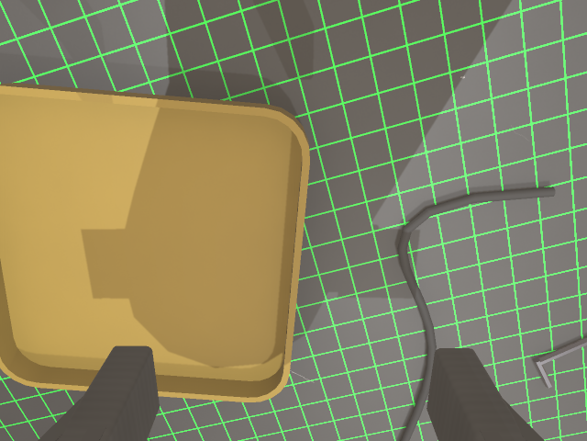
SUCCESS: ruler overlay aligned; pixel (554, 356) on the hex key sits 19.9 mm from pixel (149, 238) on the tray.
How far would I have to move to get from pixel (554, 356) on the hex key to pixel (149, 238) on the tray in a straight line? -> I think there's been a mix-up: it looks like 19.9cm, not 19.9 mm.
